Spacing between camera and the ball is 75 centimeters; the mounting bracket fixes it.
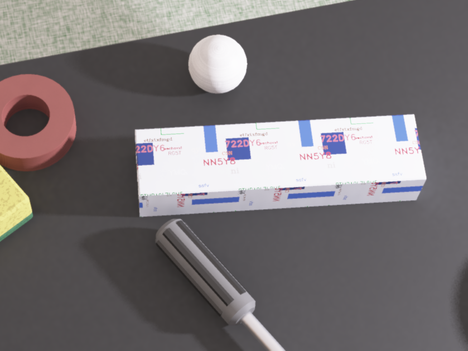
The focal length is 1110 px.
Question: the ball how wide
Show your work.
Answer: Distance ~ 75.0 cm (as stated)
Edges: (188, 64), (246, 64)
Size in pixels = 246 - 188 = 58 px
True size = distance * size in pixels / focal length = 75.0 * 58 / 1110 = 3.9 cm
